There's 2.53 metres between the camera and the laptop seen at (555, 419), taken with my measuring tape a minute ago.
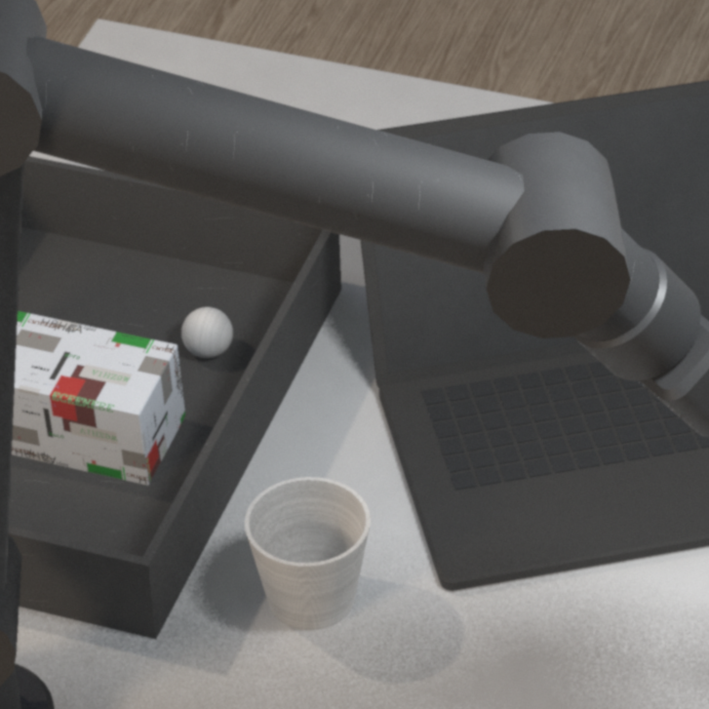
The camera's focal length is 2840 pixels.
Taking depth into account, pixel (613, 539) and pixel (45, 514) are 0.49 metres apart.
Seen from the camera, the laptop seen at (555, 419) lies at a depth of 2.53 metres.
